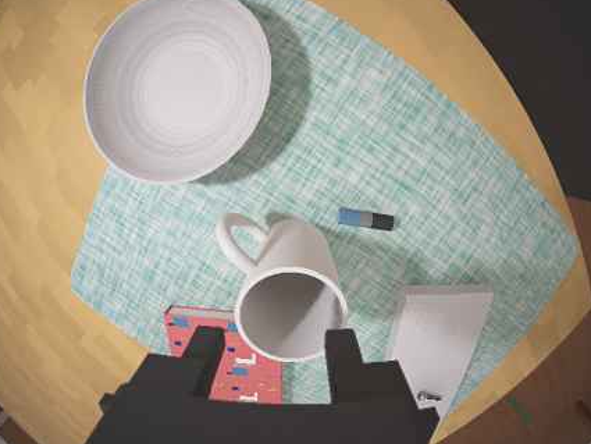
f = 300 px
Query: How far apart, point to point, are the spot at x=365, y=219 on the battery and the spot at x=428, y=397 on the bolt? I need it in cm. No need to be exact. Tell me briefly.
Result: Looks like 23 centimeters.
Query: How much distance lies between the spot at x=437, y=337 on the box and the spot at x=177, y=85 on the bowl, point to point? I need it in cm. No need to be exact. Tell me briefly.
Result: Around 36 centimeters.
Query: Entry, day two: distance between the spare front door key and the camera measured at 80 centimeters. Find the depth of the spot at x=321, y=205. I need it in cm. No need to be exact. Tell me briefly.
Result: The spot at x=321, y=205 sits about 27 centimeters away.
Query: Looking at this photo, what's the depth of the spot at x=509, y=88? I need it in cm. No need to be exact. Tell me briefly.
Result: I'd say 24 centimeters.
